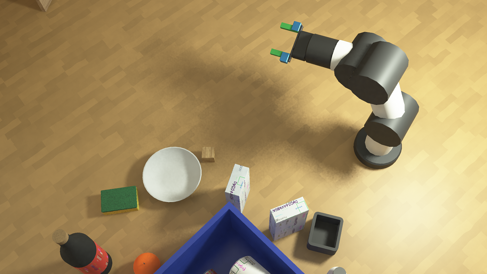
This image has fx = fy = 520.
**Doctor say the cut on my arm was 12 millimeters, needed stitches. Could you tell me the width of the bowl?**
~166 millimeters

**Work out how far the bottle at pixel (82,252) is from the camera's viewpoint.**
~1194 millimeters

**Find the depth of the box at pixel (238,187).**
~1295 millimeters

